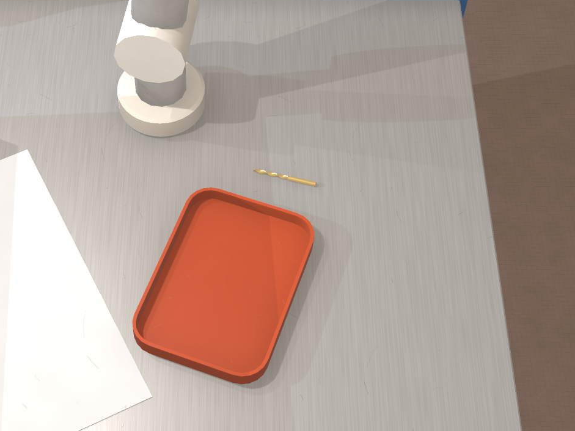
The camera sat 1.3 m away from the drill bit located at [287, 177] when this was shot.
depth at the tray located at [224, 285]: 1.23 m
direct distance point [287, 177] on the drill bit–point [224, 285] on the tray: 0.16 m
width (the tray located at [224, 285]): 0.15 m
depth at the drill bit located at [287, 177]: 1.3 m
